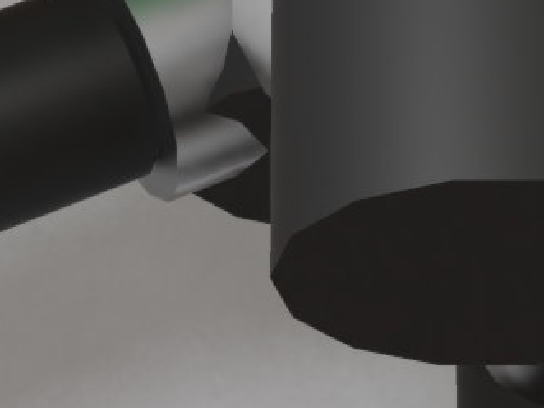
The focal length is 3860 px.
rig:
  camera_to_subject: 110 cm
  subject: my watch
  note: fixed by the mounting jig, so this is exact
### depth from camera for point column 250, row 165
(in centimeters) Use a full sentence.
The camera sees point column 250, row 165 at a depth of 106.9 cm.

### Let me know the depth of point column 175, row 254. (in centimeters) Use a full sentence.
In camera coordinates, point column 175, row 254 has a depth of 121.9 cm.

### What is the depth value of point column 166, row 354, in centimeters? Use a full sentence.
The camera is separated from point column 166, row 354 by 120.4 cm.

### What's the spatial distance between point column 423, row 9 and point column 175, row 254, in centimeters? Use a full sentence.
Taking depth into account, point column 423, row 9 and point column 175, row 254 are 41.7 cm apart.

